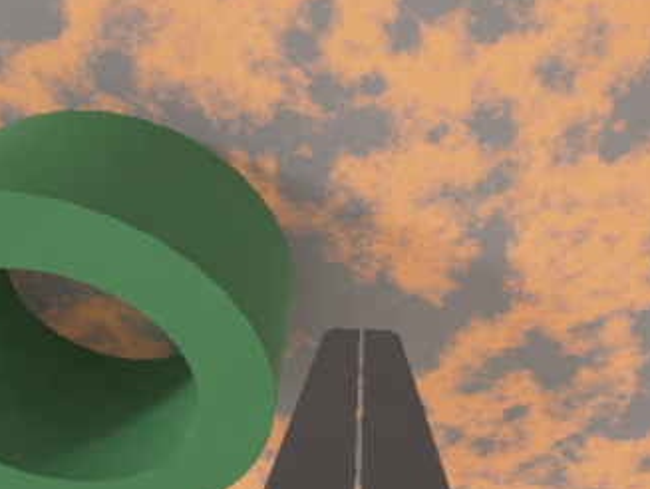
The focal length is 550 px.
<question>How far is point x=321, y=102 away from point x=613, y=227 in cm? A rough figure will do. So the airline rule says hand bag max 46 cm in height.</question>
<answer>roughly 10 cm</answer>
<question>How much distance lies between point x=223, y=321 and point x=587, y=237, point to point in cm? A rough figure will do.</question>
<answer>roughly 11 cm</answer>
